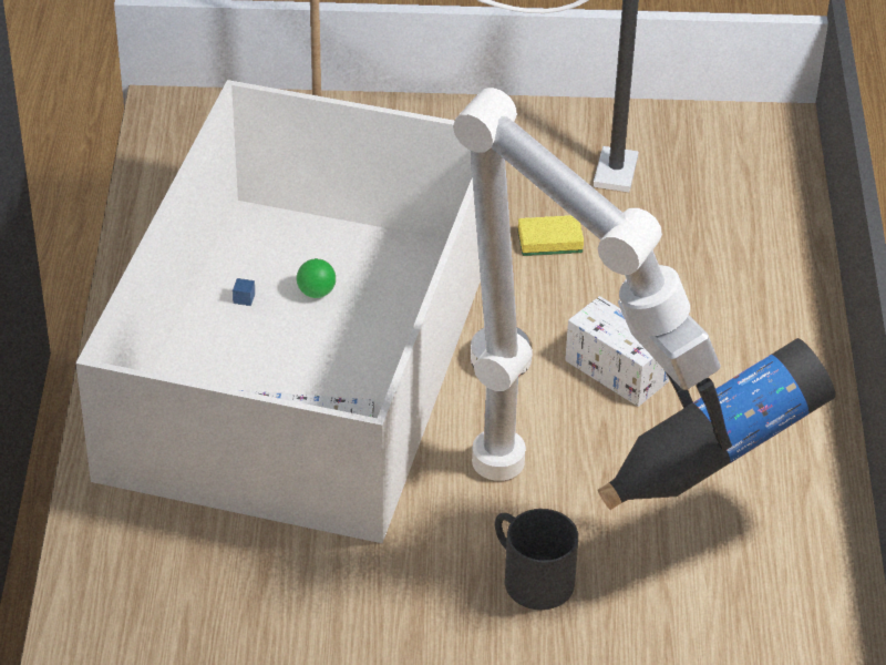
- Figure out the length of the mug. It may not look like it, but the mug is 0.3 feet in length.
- 0.3 feet.
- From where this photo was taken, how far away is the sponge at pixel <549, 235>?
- 8.3 feet.
